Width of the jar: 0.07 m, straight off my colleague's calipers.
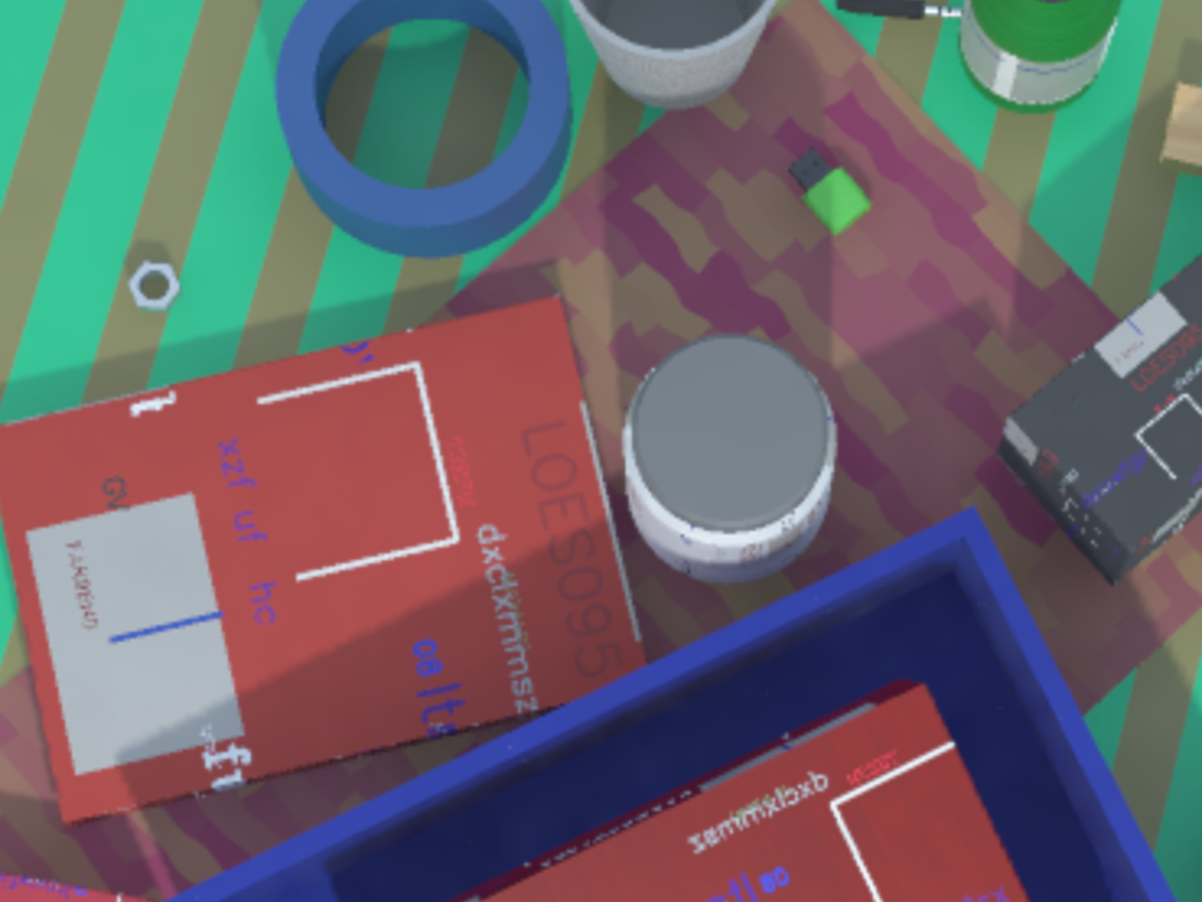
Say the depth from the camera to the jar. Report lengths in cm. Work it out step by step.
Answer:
Actual size = 7.0 cm, as given
Opposite edges: (627, 457), (832, 457)
Size in the image = 832 − 627 = 205 px
Focal length ≈ 4600 px
Distance = focal length × actual size / size in the image = 4600 × 7.0 / 205 = 157.1 cm
